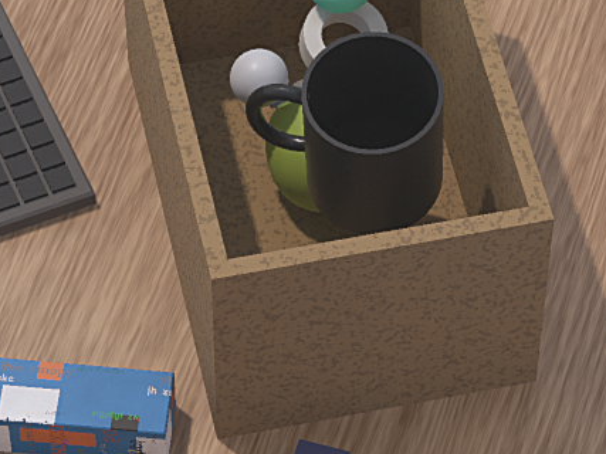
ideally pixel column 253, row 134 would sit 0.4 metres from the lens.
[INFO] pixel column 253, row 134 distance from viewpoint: 2.1 metres
